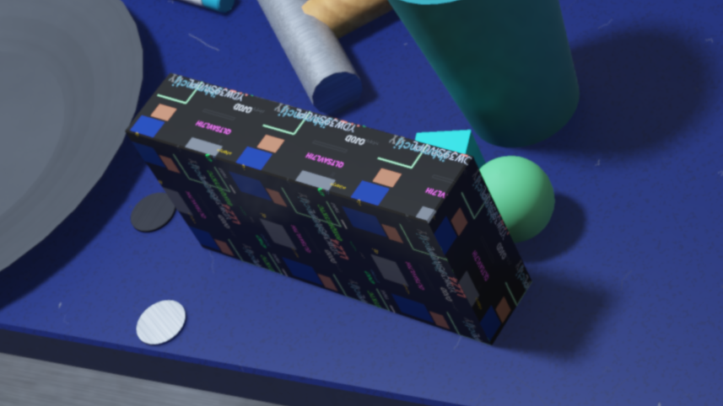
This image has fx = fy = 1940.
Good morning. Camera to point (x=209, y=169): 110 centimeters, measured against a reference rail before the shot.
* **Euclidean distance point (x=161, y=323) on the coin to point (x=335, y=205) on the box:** 18.3 centimeters
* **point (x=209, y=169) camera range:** 110 centimeters
